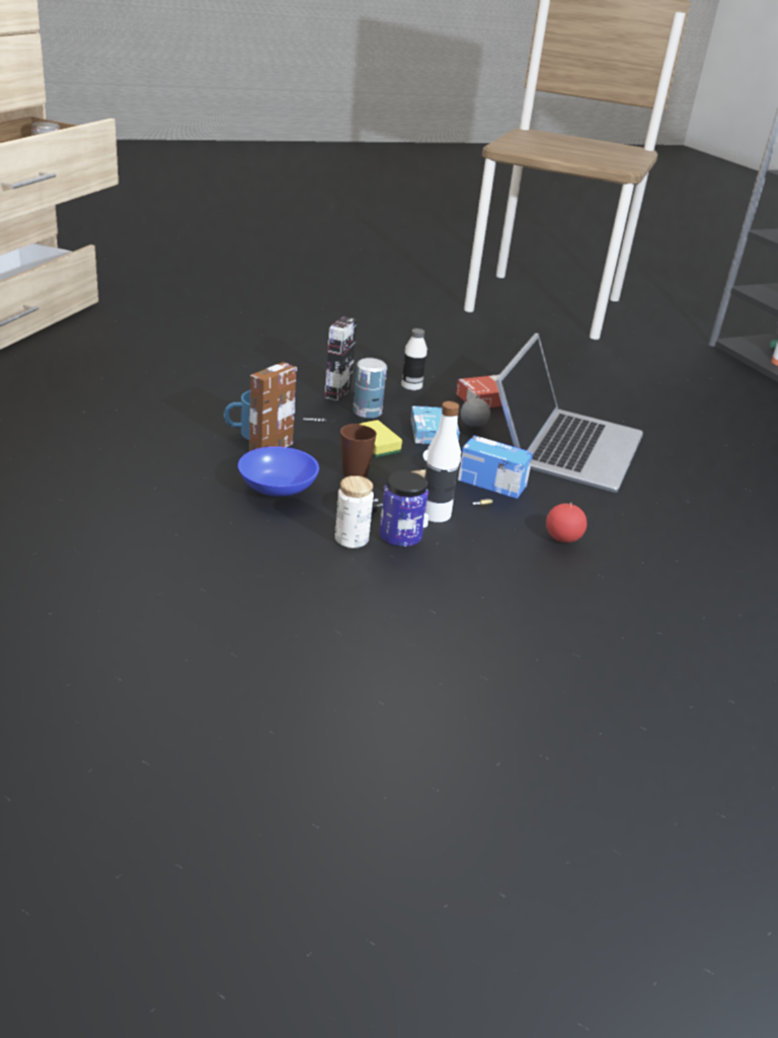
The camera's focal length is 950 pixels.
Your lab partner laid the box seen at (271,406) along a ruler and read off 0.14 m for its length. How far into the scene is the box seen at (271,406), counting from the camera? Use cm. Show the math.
Actual size ≈ 14.0 cm (given)
Edge pixels: (271, 446), (273, 366)
Size in pixels = √((273 − 271)² + (446 − 366)²) = 80 px
Distance = focal length × actual size / size in pixels = 950 × 14.0 / 80 = 166.2 cm
